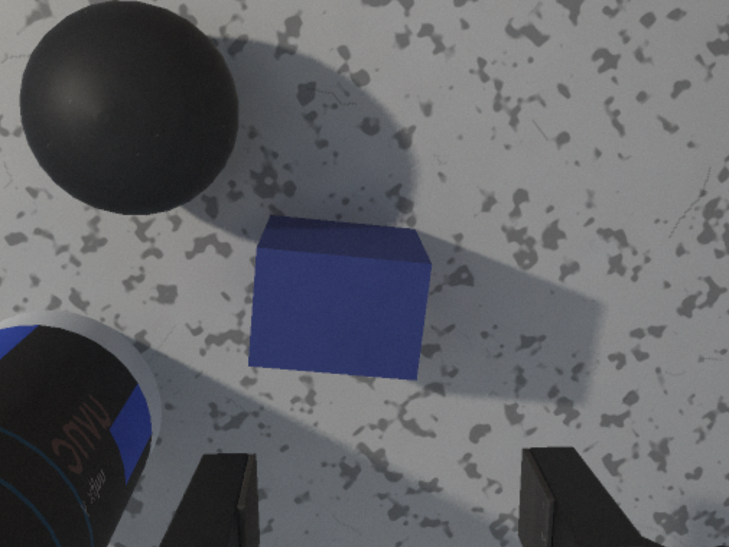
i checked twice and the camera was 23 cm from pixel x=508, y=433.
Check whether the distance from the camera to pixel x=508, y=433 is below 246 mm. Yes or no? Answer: yes
